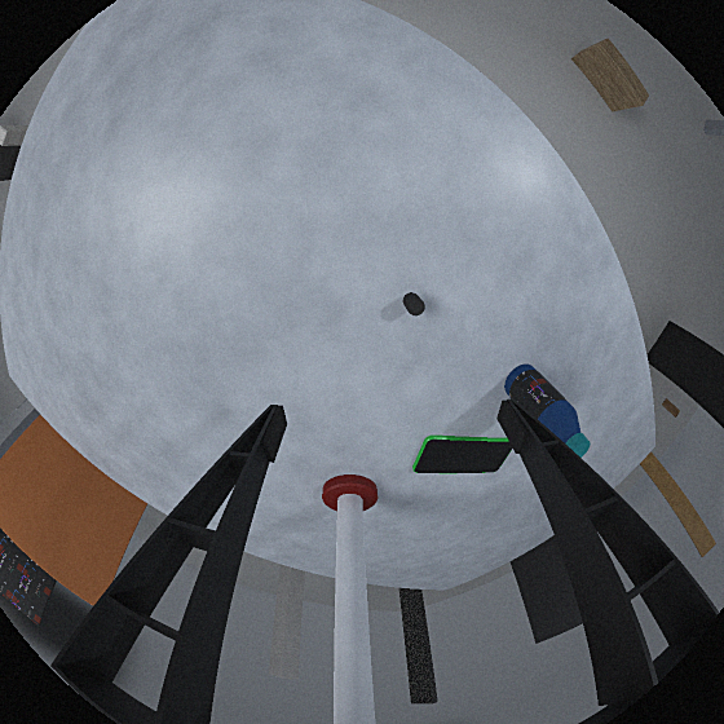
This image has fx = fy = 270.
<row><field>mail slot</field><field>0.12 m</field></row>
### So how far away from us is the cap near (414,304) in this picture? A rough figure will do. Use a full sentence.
Relative to the camera, the cap near (414,304) sits at a depth of 0.25 m.

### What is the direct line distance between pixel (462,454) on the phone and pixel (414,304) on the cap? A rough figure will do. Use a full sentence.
A straight line from pixel (462,454) on the phone to pixel (414,304) on the cap would be 0.25 m long.

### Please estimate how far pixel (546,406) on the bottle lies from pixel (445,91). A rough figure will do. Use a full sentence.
A string stretched from pixel (546,406) on the bottle to pixel (445,91) would measure 0.34 m.

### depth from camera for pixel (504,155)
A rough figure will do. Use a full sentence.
Measured from the camera, pixel (504,155) is 0.19 m away.

